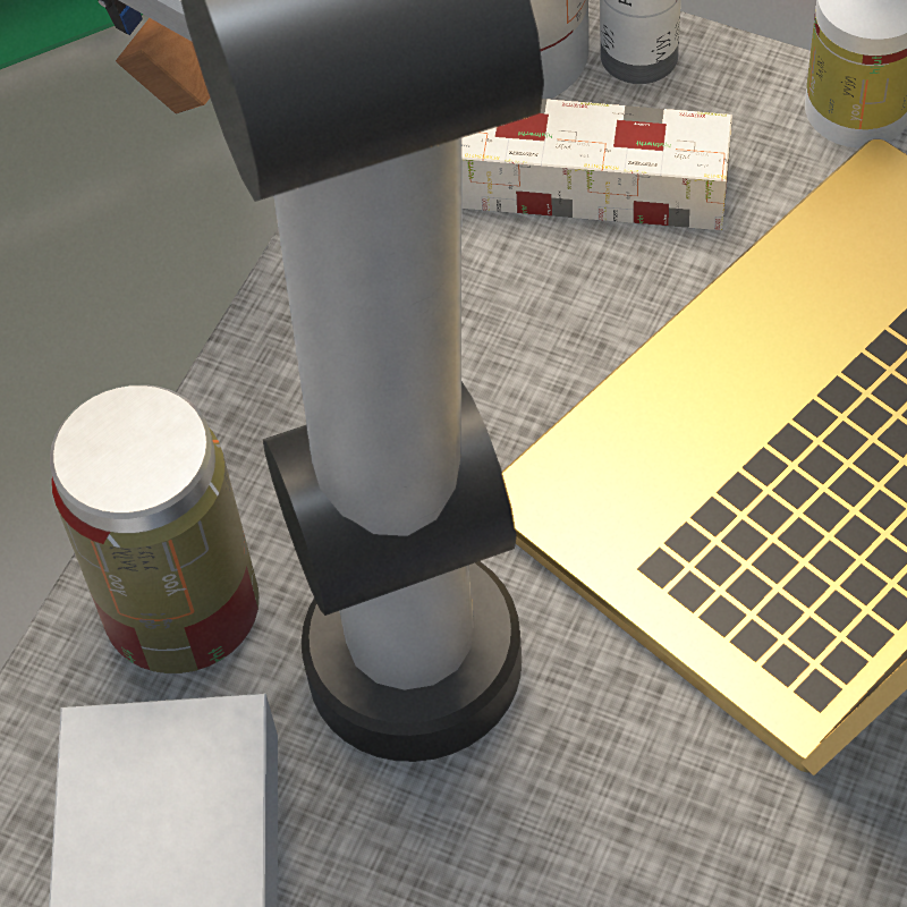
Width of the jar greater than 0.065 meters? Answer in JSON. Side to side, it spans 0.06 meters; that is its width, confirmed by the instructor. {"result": false}
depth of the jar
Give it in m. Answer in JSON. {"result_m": 0.789}
